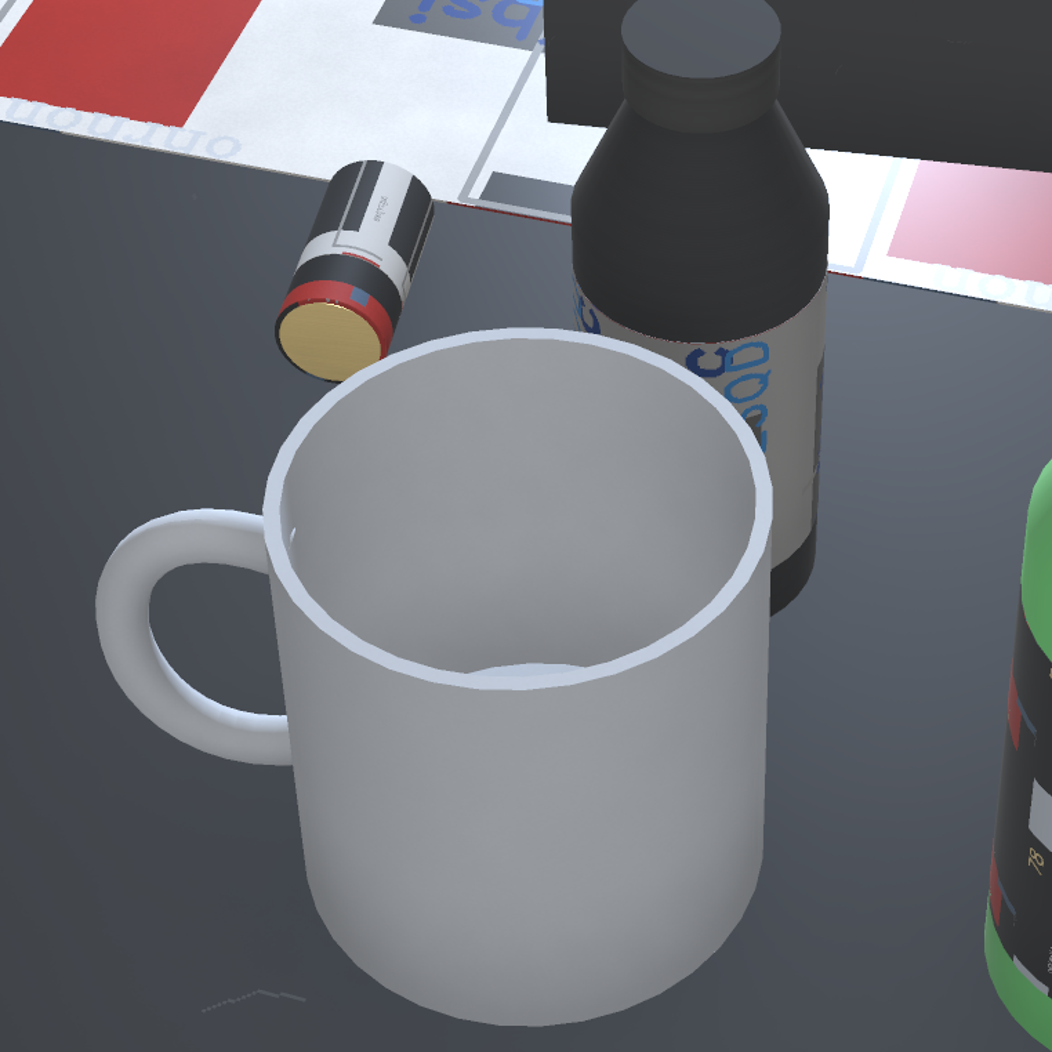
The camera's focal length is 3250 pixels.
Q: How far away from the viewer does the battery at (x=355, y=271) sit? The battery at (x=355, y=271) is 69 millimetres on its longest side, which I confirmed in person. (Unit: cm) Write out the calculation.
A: True size = 6.9 cm, as given
Opposite edges: (316, 378), (396, 165)
Size in the image = sqrt((396 - 316)**2 + (378 - 165)**2) = 228 px
Distance from the camera = focal length * true size / size in the image = 3250 * 6.9 / 228 = 98.4 cm
